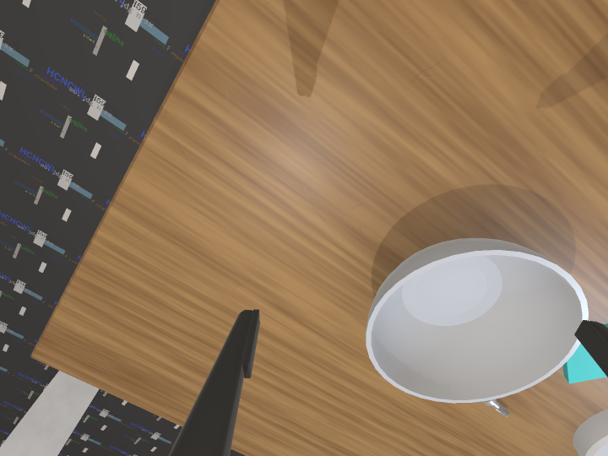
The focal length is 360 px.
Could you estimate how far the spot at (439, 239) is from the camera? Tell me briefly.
The camera depth at the spot at (439, 239) is 22.8 centimetres.
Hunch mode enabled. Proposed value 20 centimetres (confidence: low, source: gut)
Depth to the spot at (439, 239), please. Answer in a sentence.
The range from the camera to the spot at (439, 239) is 22.8 centimetres.
